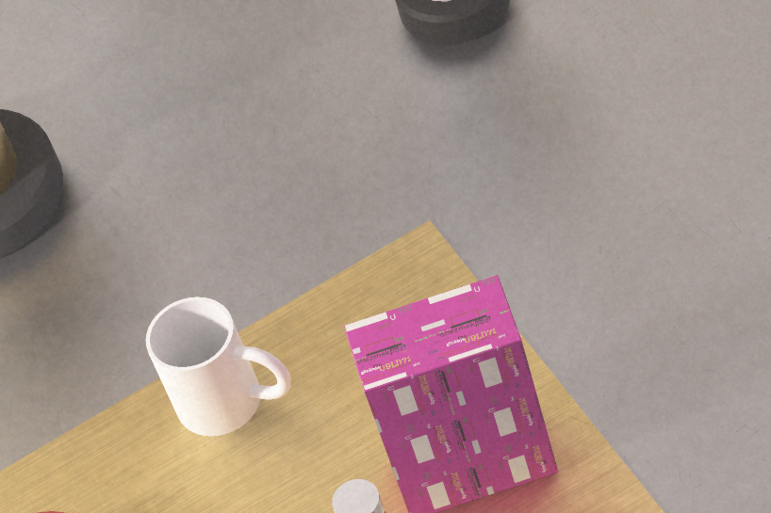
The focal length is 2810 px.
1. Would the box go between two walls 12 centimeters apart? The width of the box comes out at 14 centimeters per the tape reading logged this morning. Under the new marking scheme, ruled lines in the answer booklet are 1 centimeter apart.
No
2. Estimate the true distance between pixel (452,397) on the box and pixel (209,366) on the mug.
27 centimeters
